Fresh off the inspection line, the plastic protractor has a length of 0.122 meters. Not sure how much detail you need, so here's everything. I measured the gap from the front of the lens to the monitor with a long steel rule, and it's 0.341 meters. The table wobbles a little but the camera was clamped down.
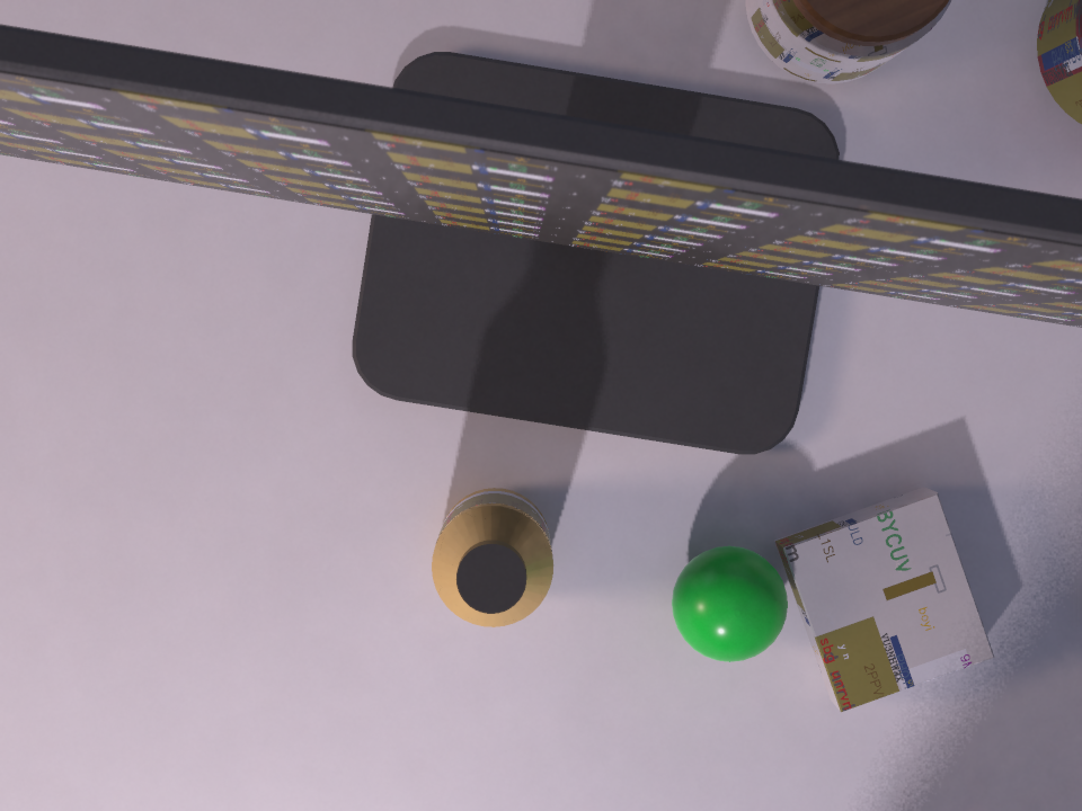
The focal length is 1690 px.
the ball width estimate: 0.046 meters
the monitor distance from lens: 0.341 meters
